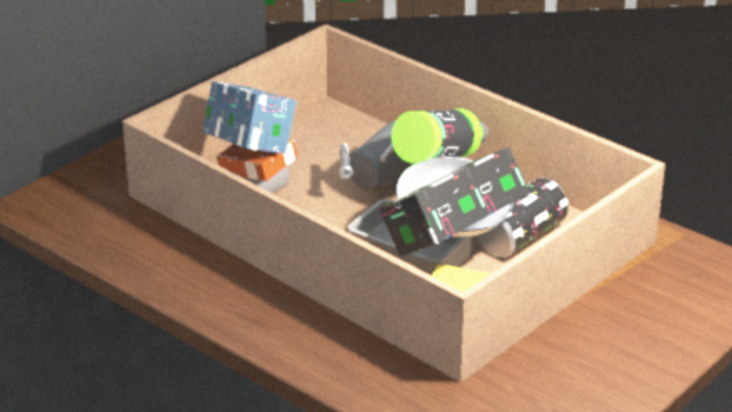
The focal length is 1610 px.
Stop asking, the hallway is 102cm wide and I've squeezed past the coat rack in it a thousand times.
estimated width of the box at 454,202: 6cm
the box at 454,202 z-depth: 192cm
